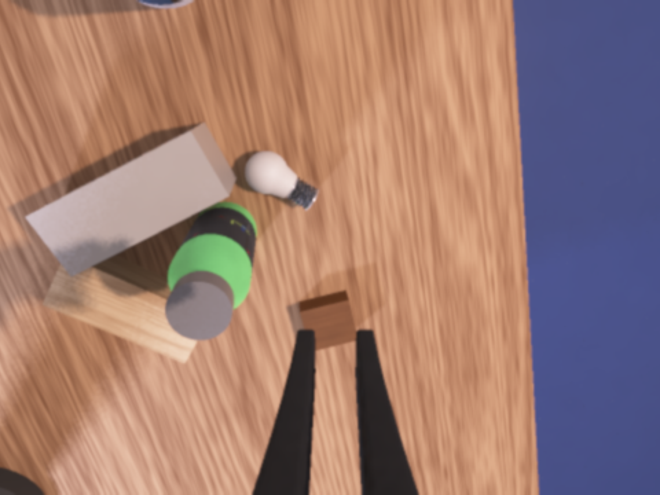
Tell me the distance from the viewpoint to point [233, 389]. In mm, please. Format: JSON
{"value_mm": 379}
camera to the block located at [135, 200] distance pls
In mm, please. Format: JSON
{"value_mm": 271}
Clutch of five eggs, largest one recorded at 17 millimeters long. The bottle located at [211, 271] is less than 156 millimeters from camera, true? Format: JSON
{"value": false}
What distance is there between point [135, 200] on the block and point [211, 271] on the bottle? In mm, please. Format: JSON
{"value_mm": 74}
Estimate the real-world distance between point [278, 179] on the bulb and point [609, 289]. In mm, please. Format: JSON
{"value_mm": 1244}
